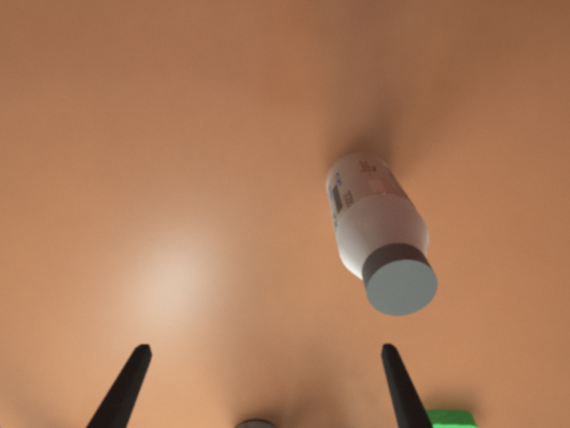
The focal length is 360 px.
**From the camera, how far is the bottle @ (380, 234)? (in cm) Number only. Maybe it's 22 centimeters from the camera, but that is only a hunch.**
16.5

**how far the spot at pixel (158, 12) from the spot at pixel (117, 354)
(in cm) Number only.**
29

